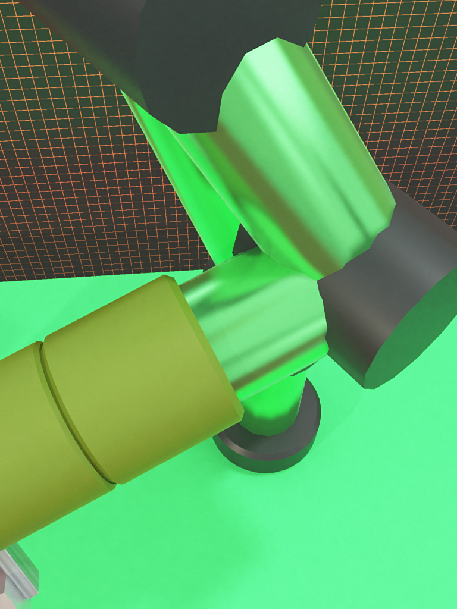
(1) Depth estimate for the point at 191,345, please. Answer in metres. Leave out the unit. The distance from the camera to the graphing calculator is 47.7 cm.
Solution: 0.249
